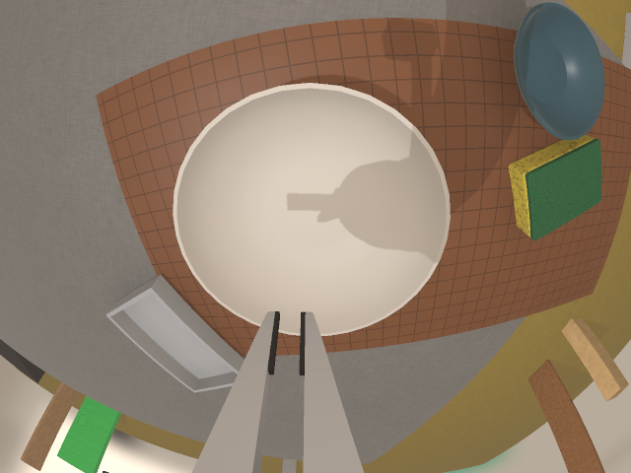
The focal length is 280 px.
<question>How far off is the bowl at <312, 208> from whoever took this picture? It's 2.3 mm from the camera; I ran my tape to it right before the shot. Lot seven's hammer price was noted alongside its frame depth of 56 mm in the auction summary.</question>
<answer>I think there's been a mix-up: it looks like 221 mm, not 2.3 mm.</answer>
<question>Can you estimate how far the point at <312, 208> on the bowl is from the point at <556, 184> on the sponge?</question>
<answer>214 mm</answer>
